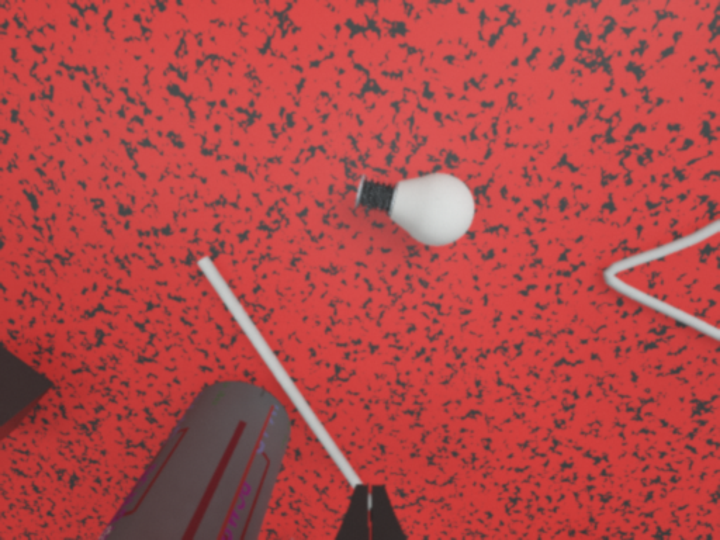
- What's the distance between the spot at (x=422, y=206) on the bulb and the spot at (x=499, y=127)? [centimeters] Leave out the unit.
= 4.6
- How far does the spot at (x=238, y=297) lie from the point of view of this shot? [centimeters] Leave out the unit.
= 19.1
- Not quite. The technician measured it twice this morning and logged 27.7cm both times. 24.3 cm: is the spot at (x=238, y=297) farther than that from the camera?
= Yes
